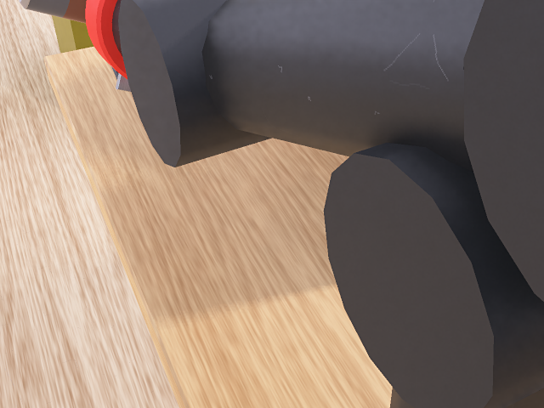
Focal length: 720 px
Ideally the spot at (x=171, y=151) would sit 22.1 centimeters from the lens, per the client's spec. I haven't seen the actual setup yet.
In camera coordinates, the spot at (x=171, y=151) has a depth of 33.4 centimeters.
